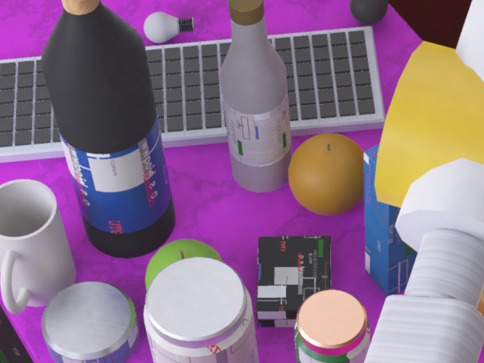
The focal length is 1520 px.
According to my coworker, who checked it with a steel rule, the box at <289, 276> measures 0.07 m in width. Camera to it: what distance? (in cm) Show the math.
Real size = 7.0 cm (given)
Opposite edges: (257, 281), (330, 281)
Size in pixels = 330 - 257 = 73 px
Distance from the camera = focal length * real size / size in pixels = 1520 * 7.0 / 73 = 145.8 cm
